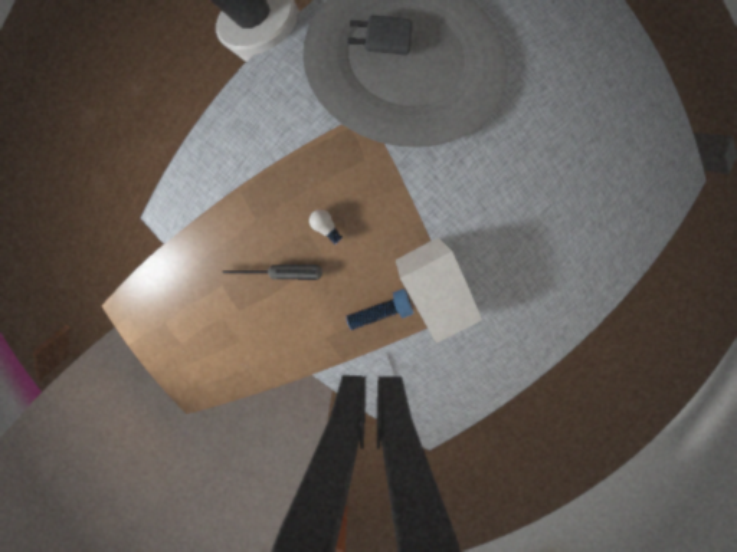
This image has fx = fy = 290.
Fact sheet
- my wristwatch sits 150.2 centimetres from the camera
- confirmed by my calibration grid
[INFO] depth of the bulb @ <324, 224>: 27.9 centimetres
